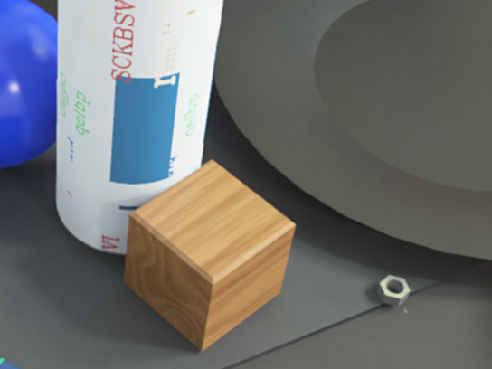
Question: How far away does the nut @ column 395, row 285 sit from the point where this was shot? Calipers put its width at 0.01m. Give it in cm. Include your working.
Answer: Physical span ≈ 1.0 cm (given)
Edge pixels: (379, 287), (408, 294)
Span in pixels = √((408 - 379)² + (294 - 287)²) = 30 px
Focal length ≈ 1220 px
Distance from the camera = focal length × physical span / span in pixels = 1220 × 1.0 / 30 = 40.7 cm
